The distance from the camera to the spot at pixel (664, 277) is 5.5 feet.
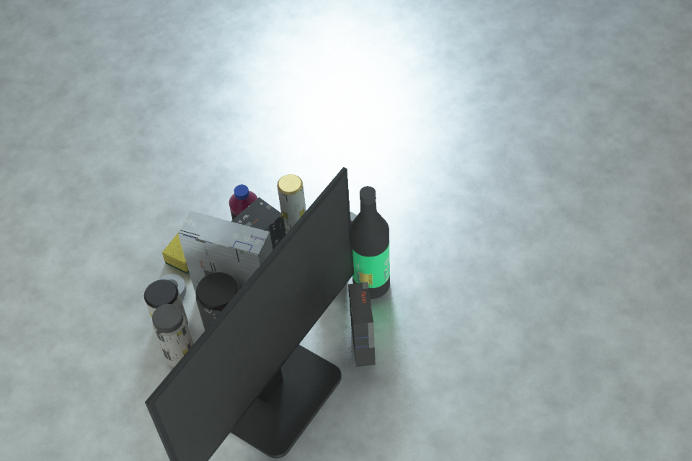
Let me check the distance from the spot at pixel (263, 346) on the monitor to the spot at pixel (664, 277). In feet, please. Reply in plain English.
As the crow flies, the spot at pixel (263, 346) on the monitor to the spot at pixel (664, 277) is 2.2 feet.
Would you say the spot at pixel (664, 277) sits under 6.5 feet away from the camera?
Yes
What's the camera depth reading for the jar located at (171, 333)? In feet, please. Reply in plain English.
Relative to the camera, the jar located at (171, 333) sits at a depth of 5 feet.
